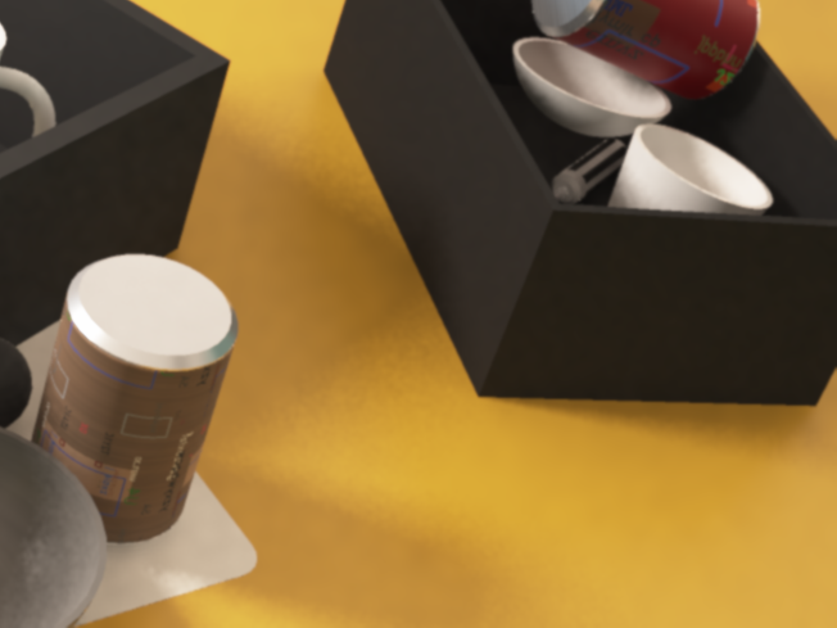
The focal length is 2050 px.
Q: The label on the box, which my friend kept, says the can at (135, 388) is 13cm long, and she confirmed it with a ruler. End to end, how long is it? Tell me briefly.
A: It's 13cm long.
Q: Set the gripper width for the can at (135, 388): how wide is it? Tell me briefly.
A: 8.6cm wide.
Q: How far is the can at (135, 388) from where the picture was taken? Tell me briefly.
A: The depth is 101.4cm.
